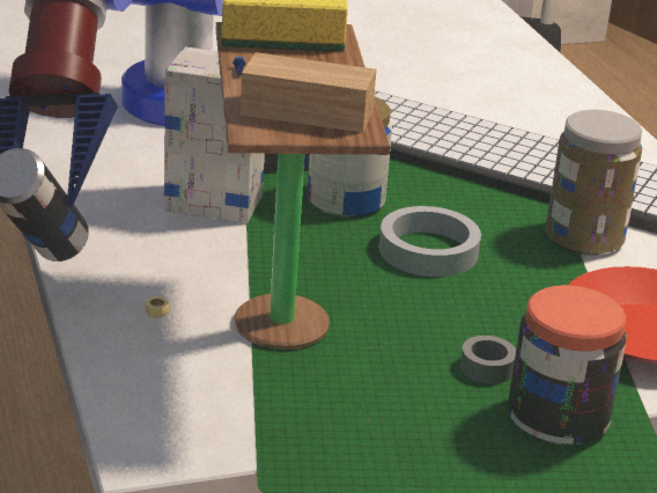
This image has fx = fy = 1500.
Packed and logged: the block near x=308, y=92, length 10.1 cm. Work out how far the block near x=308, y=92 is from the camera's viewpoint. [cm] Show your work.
Physical size = 10.1 cm (given)
Endpoints: (241, 83), (372, 101)
Apparent size = sqrt((372 - 241)^2 + (101 - 83)^2) = 132 px
Distance from the camera = focal length * physical size / apparent size = 1500 * 10.1 / 132 = 114.8 cm
